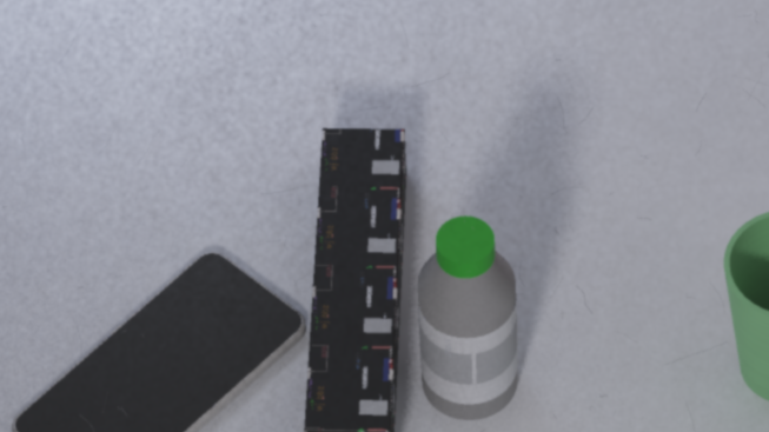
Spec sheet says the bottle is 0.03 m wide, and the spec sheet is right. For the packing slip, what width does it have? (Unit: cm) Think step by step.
True size = 3.0 cm (from the question)
So the width is 3.0 cm.
